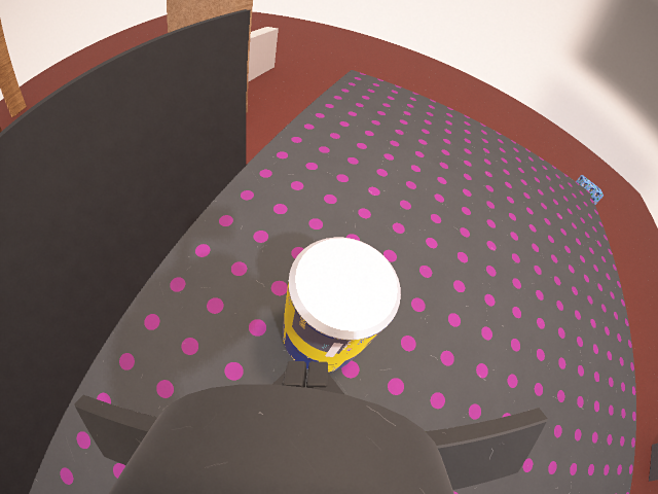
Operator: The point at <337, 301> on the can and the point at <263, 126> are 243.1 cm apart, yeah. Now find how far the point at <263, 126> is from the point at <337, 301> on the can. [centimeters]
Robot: 243.1 cm
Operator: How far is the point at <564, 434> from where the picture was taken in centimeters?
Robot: 32.4 cm
